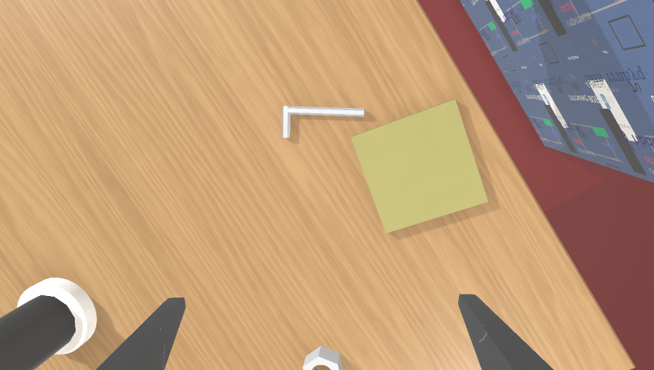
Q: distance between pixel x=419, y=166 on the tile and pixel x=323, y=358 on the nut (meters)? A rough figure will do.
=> 0.23
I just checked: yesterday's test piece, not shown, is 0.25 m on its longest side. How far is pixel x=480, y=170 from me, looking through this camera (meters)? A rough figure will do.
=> 0.41
